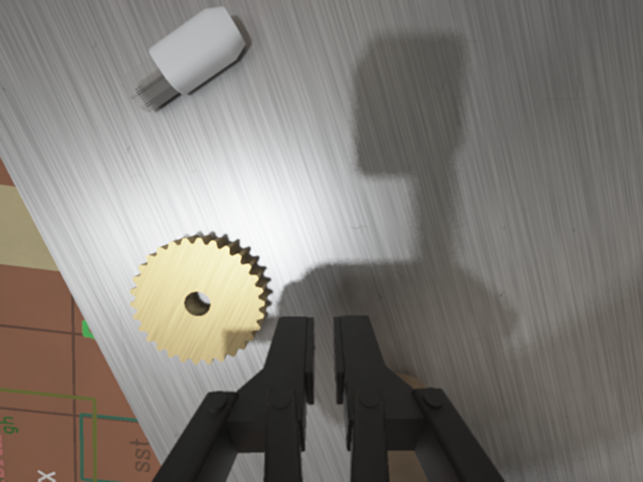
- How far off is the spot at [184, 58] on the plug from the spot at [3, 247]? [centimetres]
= 11.5
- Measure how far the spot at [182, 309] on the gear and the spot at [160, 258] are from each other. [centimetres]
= 2.3
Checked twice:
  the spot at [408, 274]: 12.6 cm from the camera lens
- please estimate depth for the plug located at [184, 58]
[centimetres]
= 9.7
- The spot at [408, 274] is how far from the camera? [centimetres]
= 12.6
